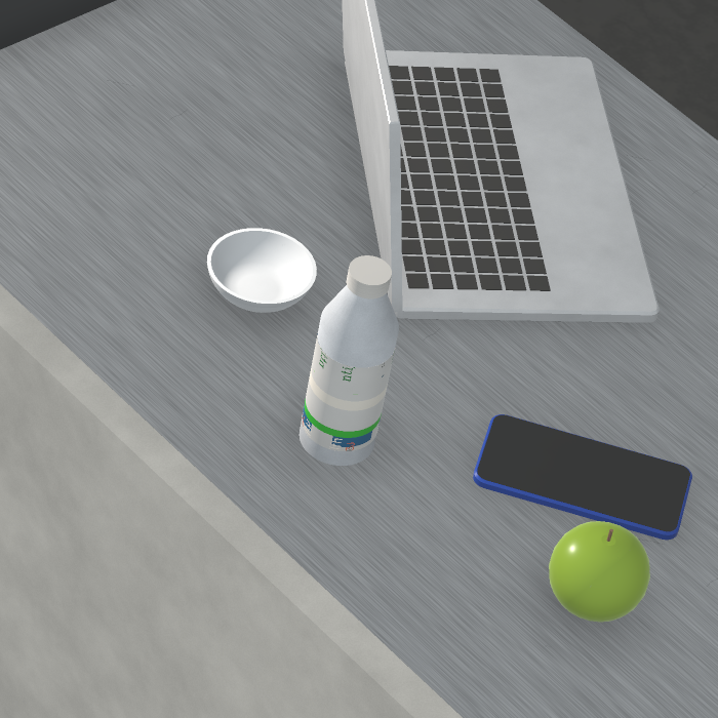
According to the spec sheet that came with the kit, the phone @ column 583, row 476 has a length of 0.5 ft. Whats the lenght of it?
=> 0.5 ft
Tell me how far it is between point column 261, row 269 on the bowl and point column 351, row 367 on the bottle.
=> roughly 0.7 ft
